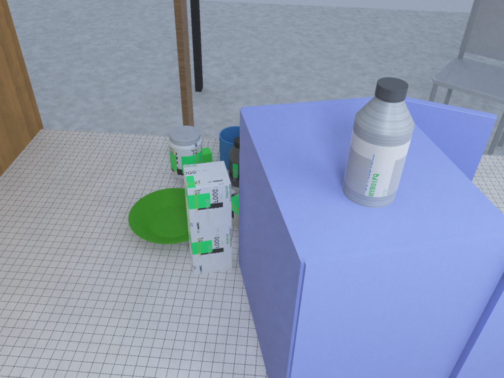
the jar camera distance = 1.03 m.
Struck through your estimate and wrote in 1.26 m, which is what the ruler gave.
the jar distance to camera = 1.26 m.
